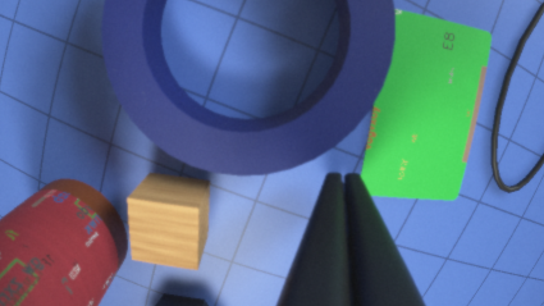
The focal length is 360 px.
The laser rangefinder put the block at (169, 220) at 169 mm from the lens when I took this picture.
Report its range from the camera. Along the camera's viewing axis, the block at (169, 220) is 169 mm out.
